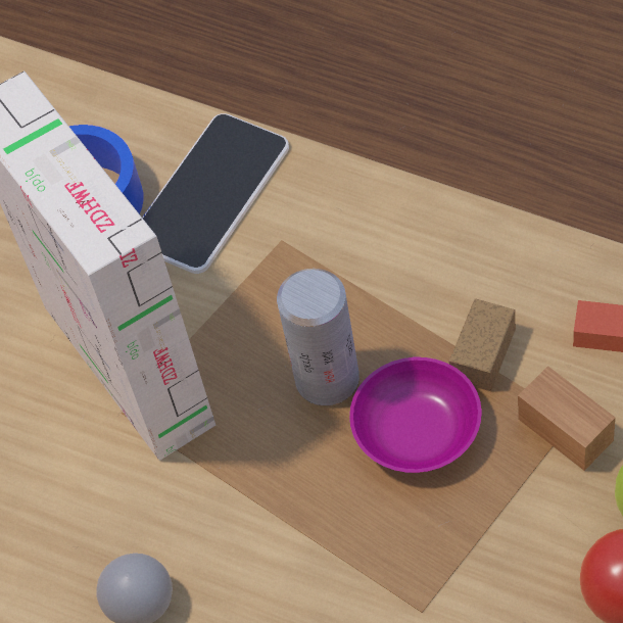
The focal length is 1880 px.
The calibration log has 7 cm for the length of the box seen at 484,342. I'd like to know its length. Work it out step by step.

Physical size ≈ 7.0 cm (as stated)
There's nothing to calculate: the length is 7.0 cm.
